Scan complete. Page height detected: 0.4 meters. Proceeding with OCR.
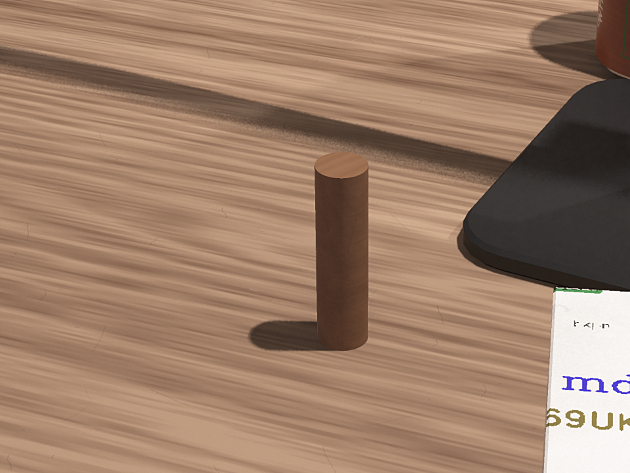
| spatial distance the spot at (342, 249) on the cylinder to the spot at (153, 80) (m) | 0.25 |
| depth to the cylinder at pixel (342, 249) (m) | 0.65 |
